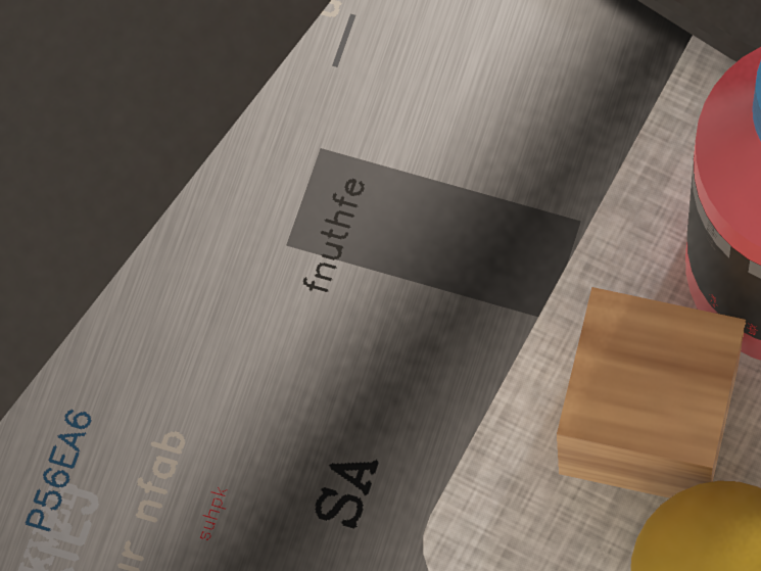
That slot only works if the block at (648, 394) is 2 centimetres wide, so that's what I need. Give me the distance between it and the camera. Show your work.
Real span ~ 3.6 cm
Edge pixels: (570, 379), (727, 413)
Apparent span = sqrt((727 - 570)**2 + (413 - 379)**2) = 161 px
Focal length ~ 2720 px
Depth = focal length * real span / apparent span = 2720 * 3.6 / 161 = 60.8 cm
